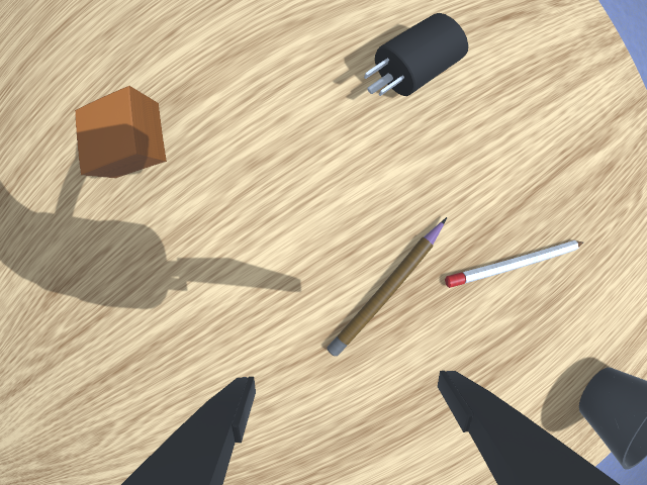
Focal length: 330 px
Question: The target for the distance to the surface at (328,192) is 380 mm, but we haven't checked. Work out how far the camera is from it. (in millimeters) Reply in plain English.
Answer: Approximately 194 mm.

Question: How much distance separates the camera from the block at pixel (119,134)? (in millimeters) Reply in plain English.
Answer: Its depth is about 146 mm.

